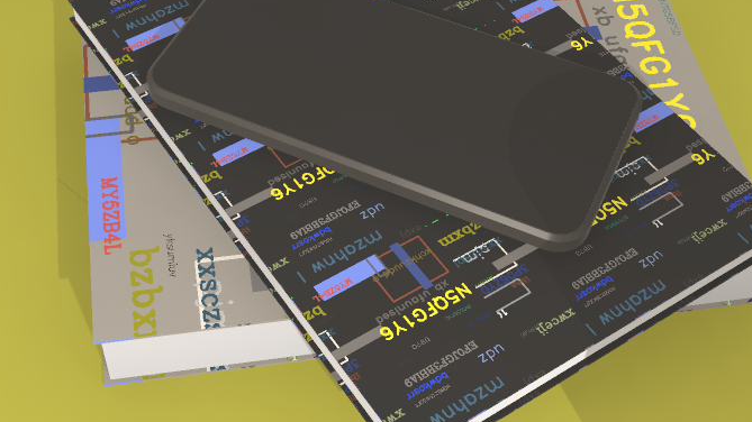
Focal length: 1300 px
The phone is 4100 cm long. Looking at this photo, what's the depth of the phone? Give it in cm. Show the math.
4100 cm can't be right, so I'll go by the picture.
True size ≈ 14.8 cm
Endpoints: (189, 17), (613, 175)
Size in pixels = √((613 − 189)² + (175 − 17)²) = 452 px
Depth = focal length × true size / size in pixels = 1300 × 14.8 / 452 = 42.6 cm
